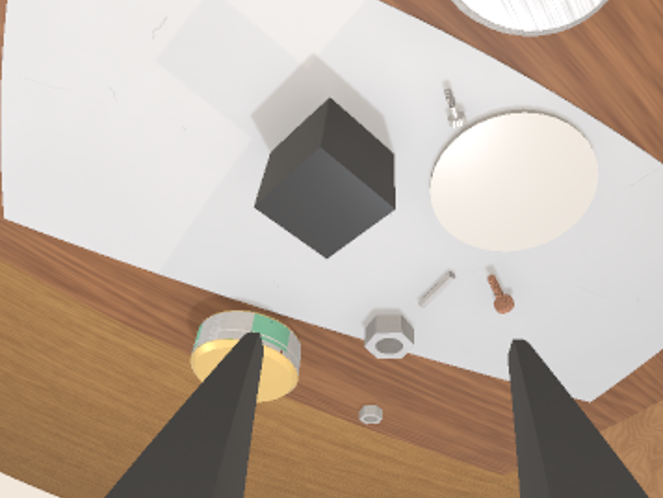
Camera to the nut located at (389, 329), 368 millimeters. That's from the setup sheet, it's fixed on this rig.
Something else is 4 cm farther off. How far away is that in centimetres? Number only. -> 40.8
